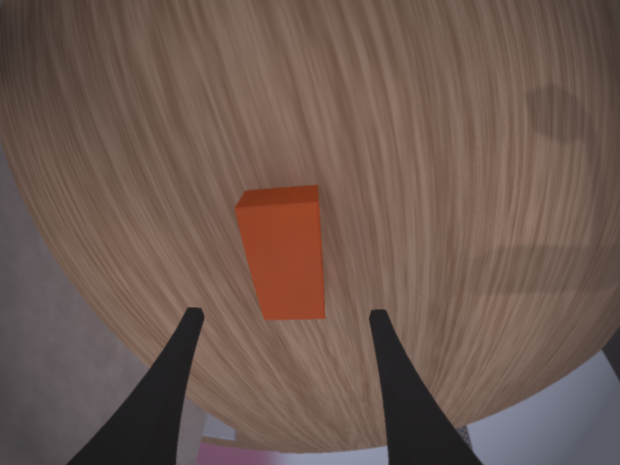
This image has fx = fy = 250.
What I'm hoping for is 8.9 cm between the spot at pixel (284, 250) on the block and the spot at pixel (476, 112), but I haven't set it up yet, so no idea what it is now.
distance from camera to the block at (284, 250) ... 11.7 cm
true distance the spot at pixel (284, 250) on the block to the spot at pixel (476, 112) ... 12 cm
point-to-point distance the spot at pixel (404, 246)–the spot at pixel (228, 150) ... 11 cm
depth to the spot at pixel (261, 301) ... 13.5 cm
